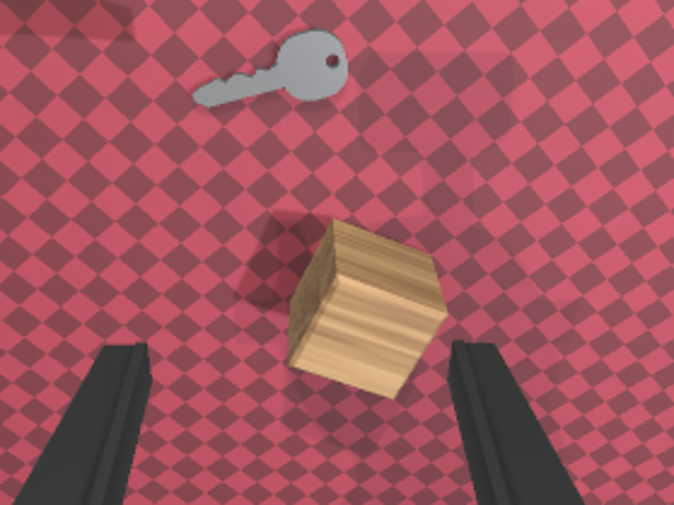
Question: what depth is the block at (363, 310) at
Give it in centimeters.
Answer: 21 centimeters

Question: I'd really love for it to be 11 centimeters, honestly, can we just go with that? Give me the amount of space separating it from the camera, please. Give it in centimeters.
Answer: 21 centimeters

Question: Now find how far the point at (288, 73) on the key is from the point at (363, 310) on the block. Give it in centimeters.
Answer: 7 centimeters

